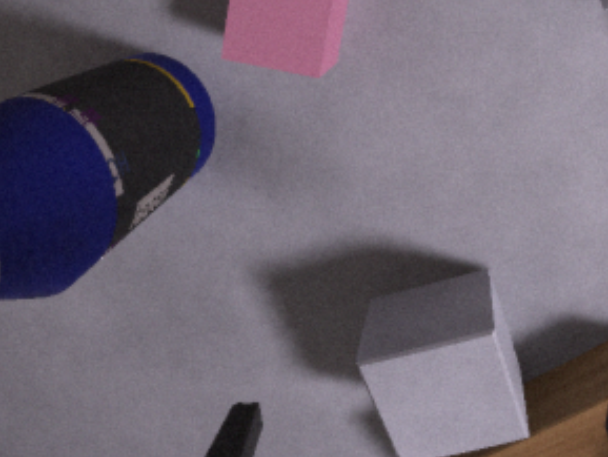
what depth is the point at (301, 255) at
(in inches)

9.7

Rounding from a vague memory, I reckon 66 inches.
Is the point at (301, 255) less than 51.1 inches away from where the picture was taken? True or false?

true

